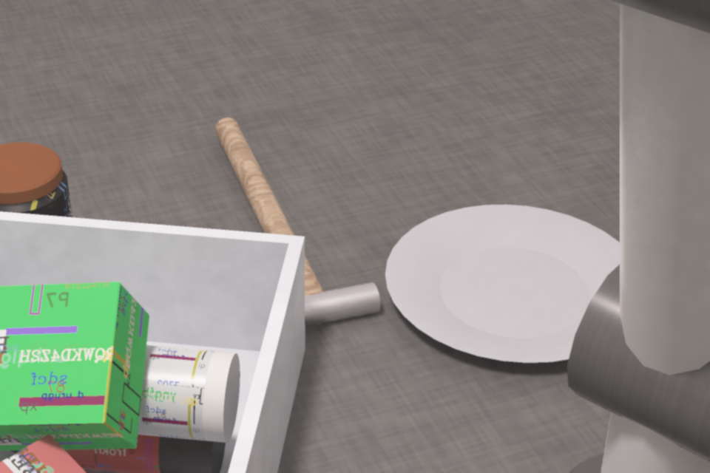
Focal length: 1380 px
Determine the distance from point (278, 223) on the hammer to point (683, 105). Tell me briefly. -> ~64.8 centimeters
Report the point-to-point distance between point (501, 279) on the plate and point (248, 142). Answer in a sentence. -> The distance is about 34.7 centimeters.
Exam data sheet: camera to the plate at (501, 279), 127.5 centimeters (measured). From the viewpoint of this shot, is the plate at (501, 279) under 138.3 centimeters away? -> yep
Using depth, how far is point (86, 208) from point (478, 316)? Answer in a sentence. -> It comes to 41.1 centimeters.
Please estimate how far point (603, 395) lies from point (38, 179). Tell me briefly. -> 53.4 centimeters
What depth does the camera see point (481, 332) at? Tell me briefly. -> Depth: 121.1 centimeters.
